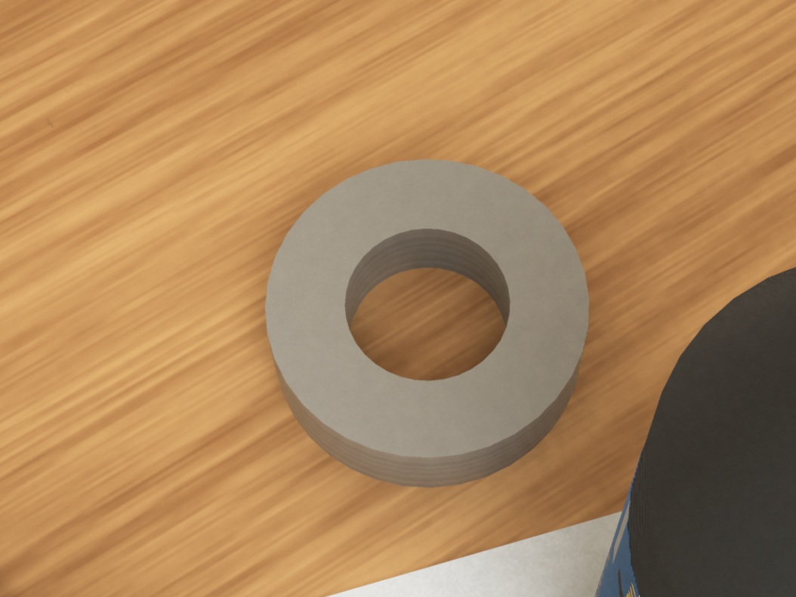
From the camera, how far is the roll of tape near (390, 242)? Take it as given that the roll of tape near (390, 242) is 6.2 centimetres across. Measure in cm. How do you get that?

Real size = 6.2 cm (given)
Opposite edges: (266, 323), (587, 323)
Size in pixels = 587 - 266 = 321 px
Focal length ≈ 1840 px
Depth = focal length · real size / size in pixels = 1840 · 6.2 / 321 = 35.5 cm
